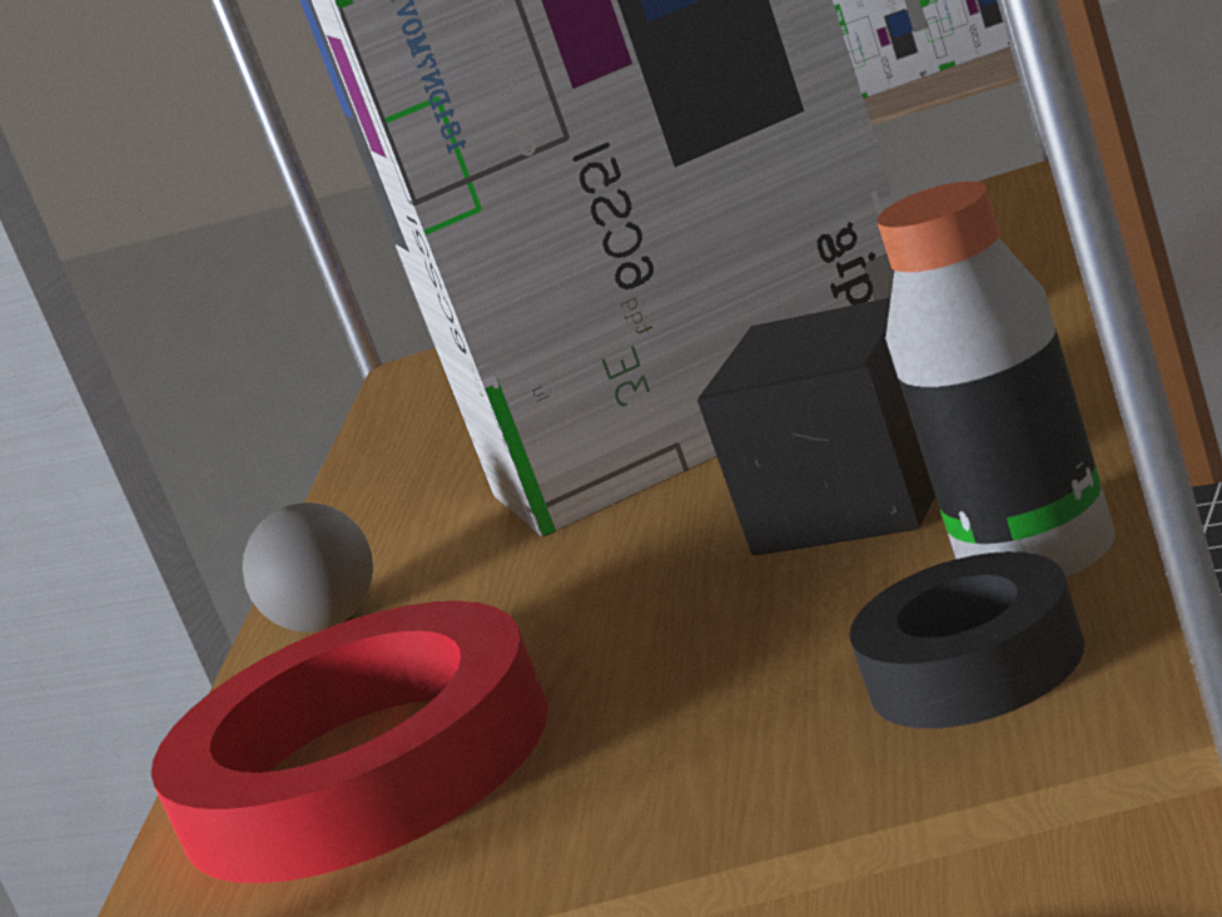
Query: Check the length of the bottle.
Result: The overall length of the bottle works out to 10 centimeters.
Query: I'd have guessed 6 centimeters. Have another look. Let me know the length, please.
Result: The span of the bottle along its longest direction is 10 centimeters.
